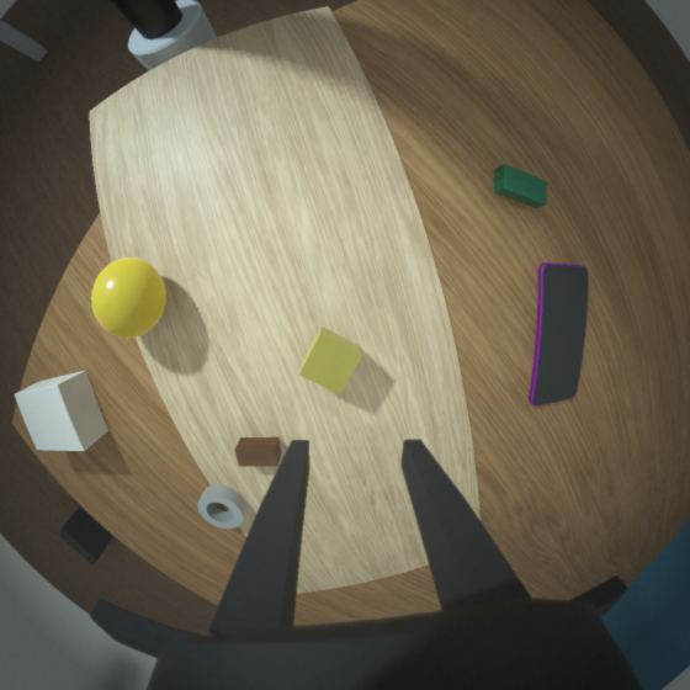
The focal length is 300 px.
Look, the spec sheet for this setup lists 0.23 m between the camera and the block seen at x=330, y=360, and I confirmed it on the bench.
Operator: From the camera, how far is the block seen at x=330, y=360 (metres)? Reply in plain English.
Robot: It's 0.23 metres away.
